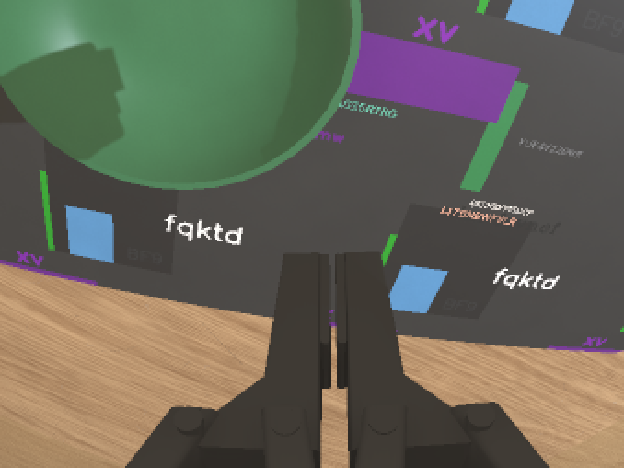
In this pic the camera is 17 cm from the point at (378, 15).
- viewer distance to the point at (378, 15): 17 cm
